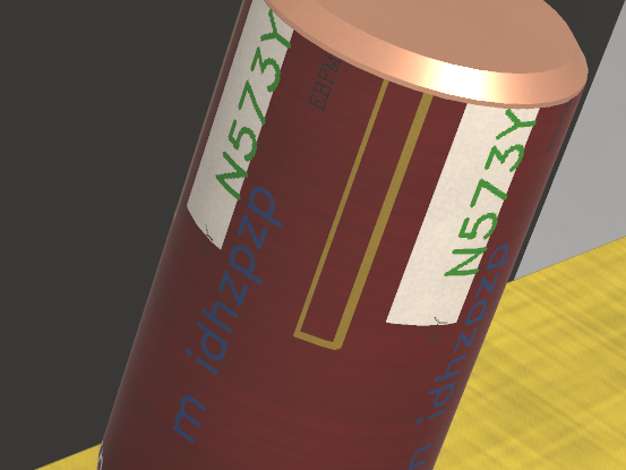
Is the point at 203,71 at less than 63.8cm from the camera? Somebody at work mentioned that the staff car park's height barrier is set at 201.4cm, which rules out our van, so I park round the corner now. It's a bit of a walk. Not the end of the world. no
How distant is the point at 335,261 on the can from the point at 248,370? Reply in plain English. Close to 3cm.
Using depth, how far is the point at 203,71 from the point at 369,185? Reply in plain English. Roughly 47.5cm in a straight line.
